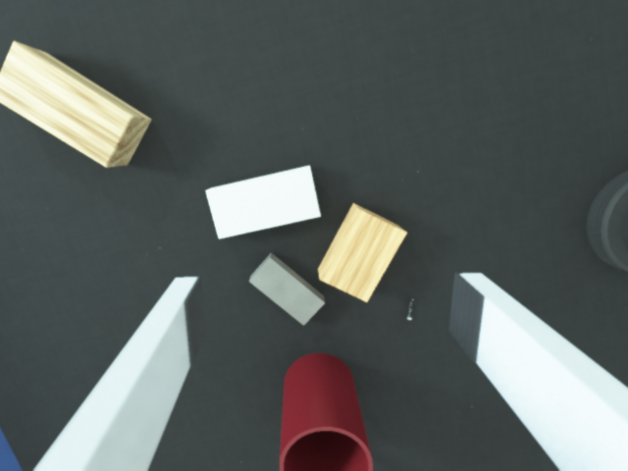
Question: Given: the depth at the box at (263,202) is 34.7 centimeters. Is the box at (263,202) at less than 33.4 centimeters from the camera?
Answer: No

